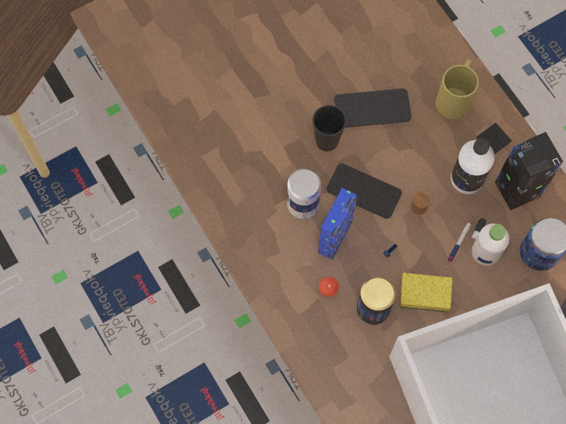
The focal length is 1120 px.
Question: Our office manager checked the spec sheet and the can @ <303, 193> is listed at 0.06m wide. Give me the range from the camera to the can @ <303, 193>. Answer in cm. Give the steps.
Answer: Real size = 6.0 cm (your figure)
Endpoints: (287, 193), (320, 194)
Apparent size = √((320 − 287)² + (194 − 193)²) = 33 px
Depth = focal length × real size / apparent size = 1120 × 6.0 / 33 = 203.6 cm
